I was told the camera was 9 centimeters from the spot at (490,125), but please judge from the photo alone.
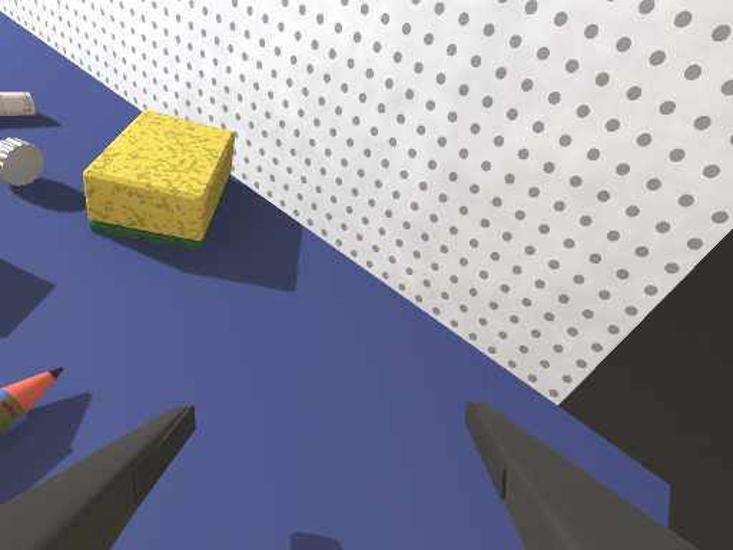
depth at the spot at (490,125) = 51 centimeters
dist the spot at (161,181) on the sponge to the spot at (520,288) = 46 centimeters
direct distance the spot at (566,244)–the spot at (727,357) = 205 centimeters
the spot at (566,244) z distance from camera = 51 centimeters
